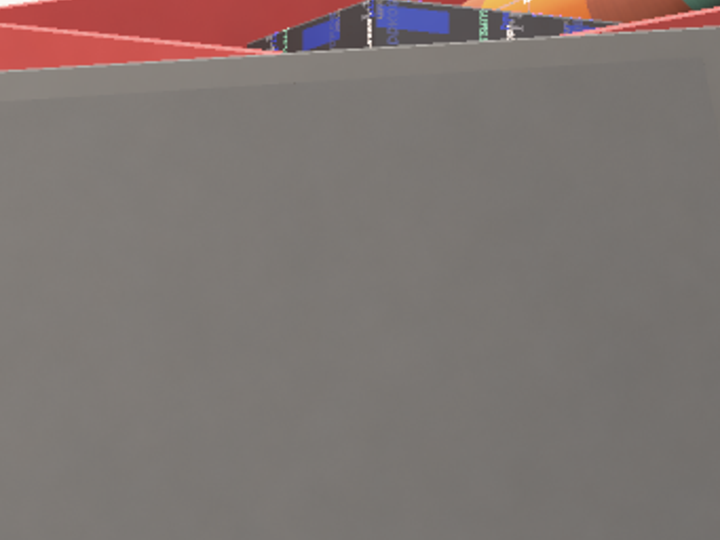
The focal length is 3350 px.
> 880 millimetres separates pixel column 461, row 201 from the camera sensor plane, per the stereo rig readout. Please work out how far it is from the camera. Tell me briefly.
It's 880 millimetres, as stated.
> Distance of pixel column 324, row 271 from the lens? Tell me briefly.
866 millimetres.
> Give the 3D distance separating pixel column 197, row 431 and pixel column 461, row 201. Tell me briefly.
97 millimetres
